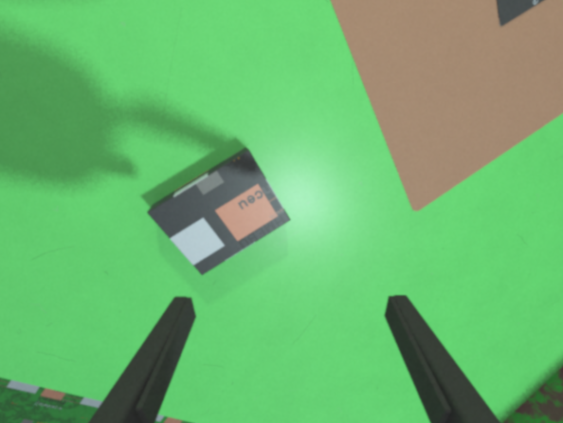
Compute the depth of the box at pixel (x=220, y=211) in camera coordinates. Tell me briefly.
20.7 centimetres.

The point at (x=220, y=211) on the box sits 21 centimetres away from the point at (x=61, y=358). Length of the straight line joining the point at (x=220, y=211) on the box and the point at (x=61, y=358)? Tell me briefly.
Based on your figure, 21 centimetres.

